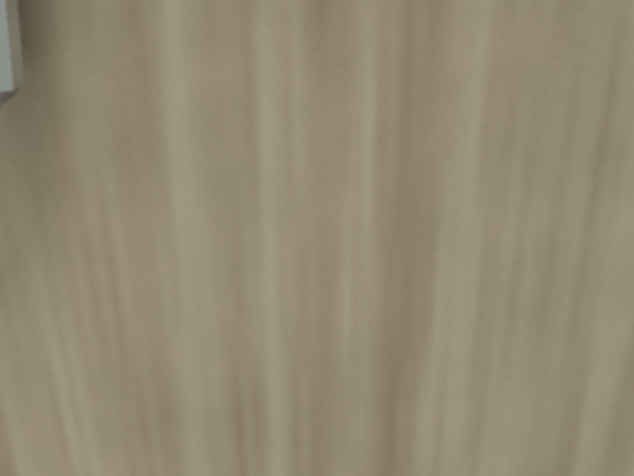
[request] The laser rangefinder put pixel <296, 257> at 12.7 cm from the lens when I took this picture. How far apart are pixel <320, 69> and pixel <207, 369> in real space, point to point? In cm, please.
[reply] 4.9 cm.
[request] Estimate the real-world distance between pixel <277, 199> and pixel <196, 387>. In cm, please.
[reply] 3.4 cm.
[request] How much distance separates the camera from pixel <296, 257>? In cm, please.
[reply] 12.7 cm.
